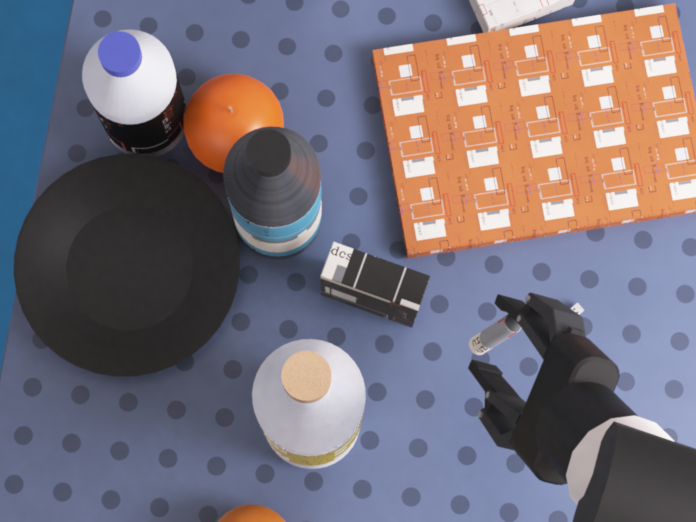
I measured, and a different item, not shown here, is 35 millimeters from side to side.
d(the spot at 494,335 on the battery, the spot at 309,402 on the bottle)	204 millimeters
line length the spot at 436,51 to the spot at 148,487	413 millimeters
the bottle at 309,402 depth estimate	996 millimeters
